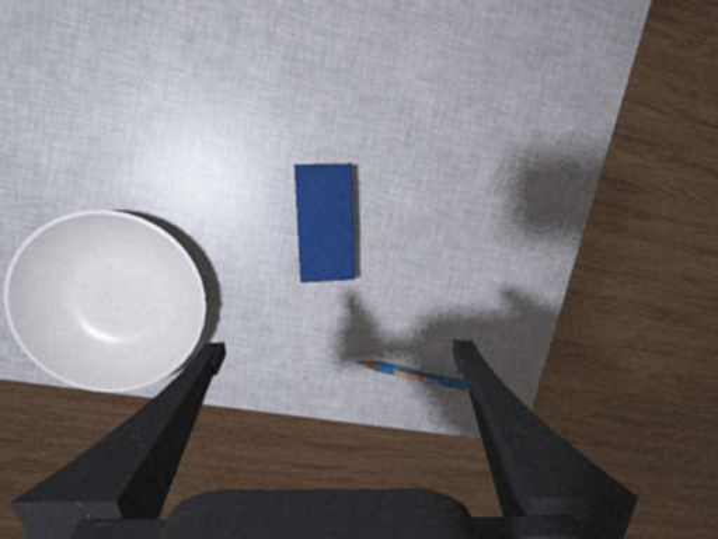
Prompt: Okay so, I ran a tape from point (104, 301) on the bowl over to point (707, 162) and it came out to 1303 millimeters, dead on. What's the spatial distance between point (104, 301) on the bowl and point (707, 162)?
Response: 1303 millimeters

